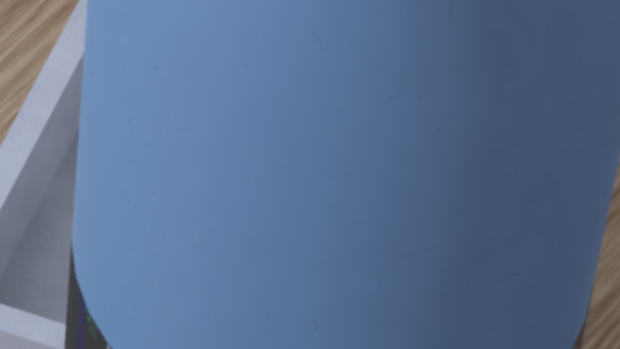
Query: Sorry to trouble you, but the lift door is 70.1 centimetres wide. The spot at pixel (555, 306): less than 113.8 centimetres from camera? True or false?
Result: True.
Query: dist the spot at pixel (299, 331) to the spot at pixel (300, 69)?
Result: 5.5 centimetres.
